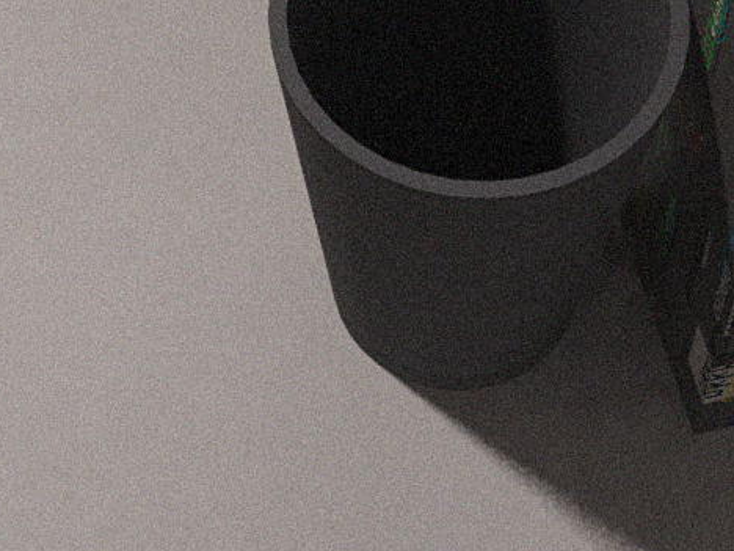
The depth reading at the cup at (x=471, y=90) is 49 centimeters.
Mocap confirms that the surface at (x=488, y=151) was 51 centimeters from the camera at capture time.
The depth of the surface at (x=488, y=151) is 51 centimeters.
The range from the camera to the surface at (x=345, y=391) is 50 centimeters.
